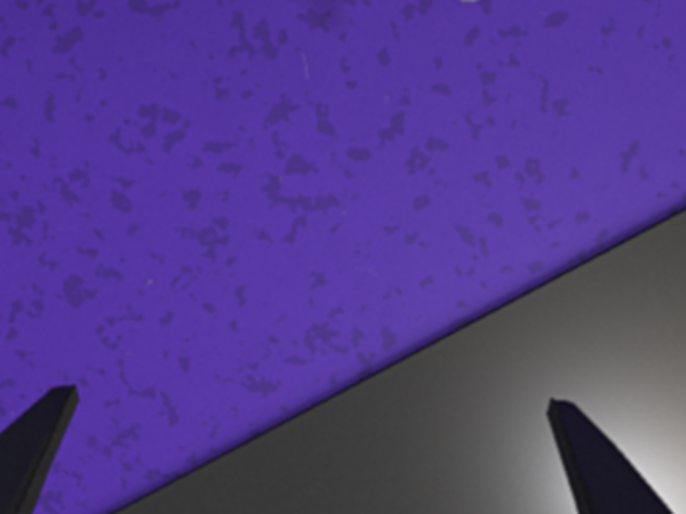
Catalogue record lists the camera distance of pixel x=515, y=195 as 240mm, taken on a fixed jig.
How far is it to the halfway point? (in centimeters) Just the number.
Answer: 12
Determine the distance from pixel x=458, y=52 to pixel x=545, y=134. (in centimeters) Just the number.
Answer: 3.9
